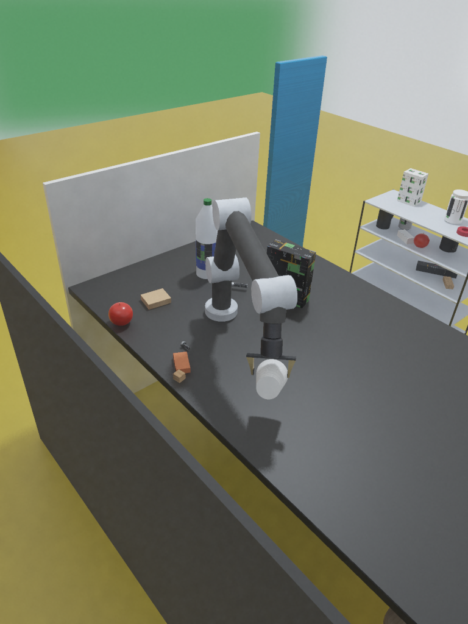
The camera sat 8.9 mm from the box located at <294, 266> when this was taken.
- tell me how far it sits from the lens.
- I think there's been a mix-up: it looks like 1770 mm, not 8.9 mm.
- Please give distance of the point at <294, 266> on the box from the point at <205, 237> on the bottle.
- 352 mm
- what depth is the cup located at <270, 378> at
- 1292 mm
